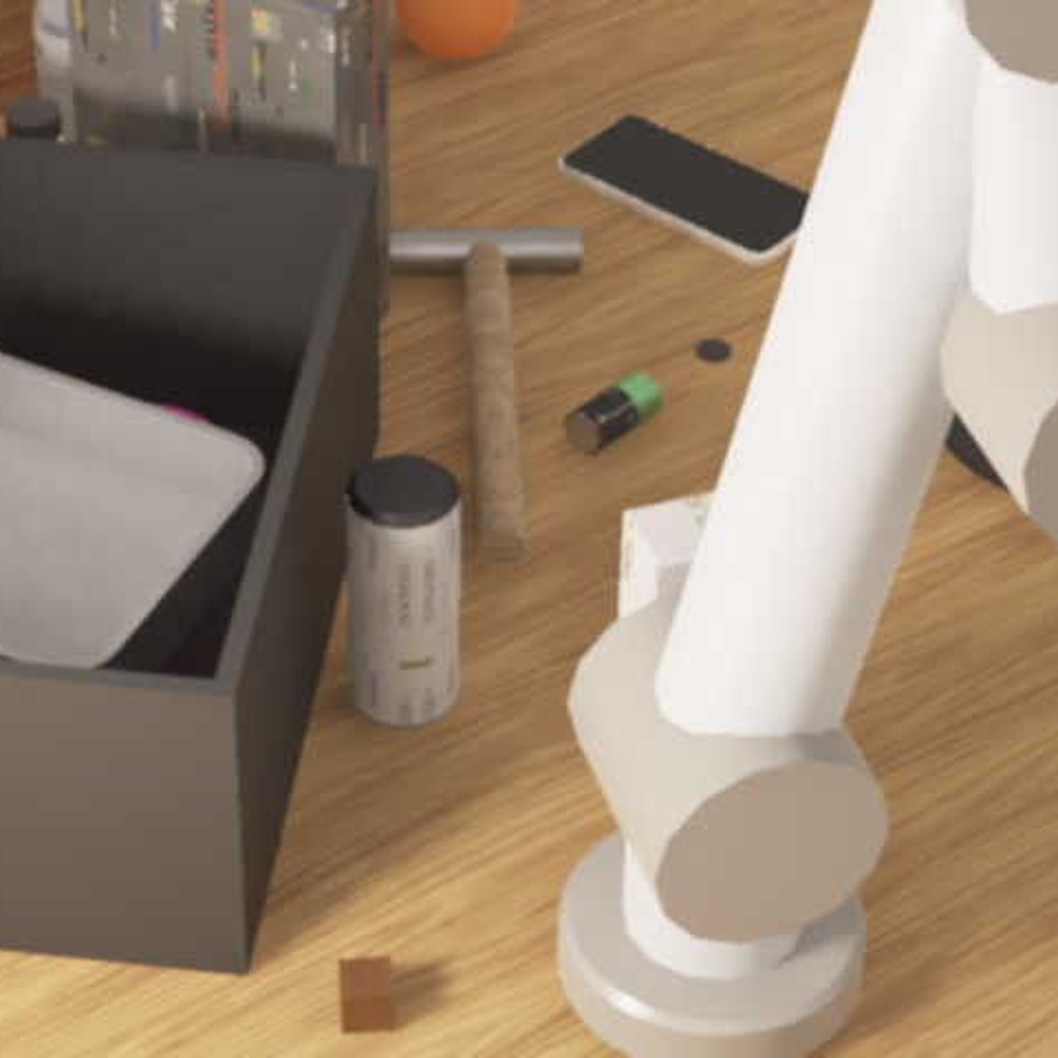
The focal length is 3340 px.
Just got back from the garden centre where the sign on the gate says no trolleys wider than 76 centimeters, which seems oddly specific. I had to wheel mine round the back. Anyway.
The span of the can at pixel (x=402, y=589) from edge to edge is 5 centimeters.
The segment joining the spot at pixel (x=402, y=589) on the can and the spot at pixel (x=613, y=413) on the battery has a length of 26 centimeters.
